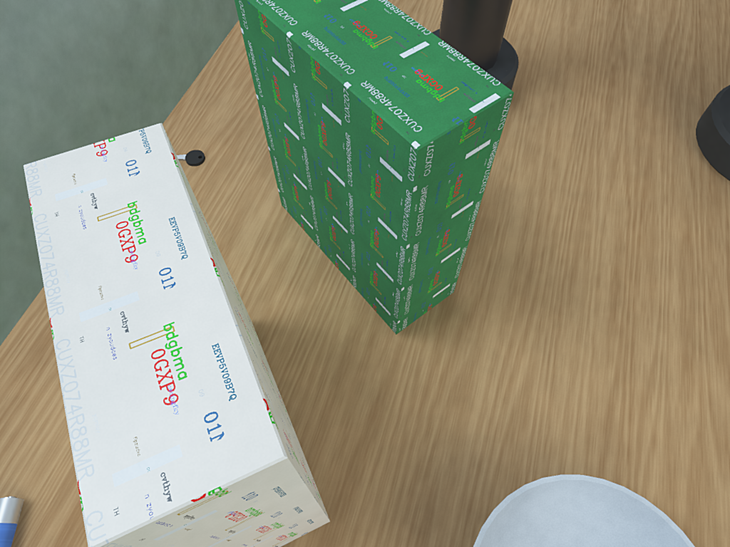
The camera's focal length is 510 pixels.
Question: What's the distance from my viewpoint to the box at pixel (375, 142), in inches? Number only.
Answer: 10.1

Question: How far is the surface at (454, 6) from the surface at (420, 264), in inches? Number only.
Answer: 10.7

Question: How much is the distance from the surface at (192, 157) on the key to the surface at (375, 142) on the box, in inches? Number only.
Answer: 11.7

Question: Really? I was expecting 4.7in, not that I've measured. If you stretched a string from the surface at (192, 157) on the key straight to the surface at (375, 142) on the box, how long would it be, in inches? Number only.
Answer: 11.7

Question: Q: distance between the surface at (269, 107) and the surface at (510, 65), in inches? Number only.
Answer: 11.1

